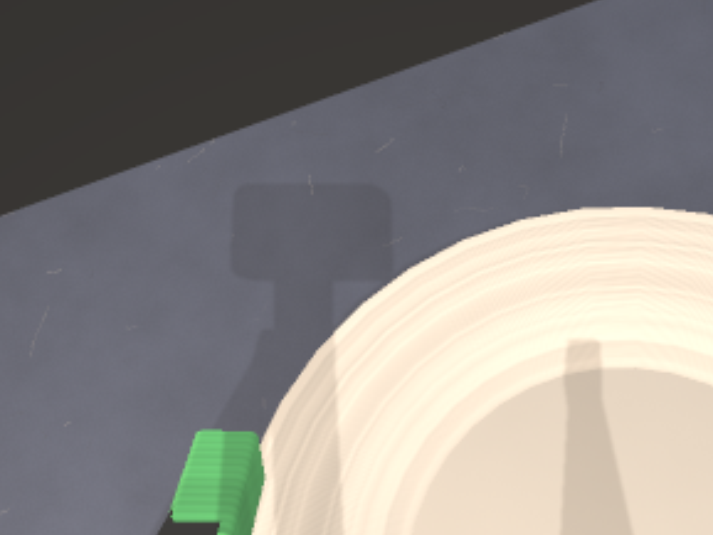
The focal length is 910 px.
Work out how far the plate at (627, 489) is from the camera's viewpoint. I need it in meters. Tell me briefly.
The distance between the lens and the plate at (627, 489) is 0.256 meters.

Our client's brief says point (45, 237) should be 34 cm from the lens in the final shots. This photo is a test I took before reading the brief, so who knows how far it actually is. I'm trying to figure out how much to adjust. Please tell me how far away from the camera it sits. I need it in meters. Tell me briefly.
Seen from the camera, point (45, 237) lies at a depth of 0.343 meters.

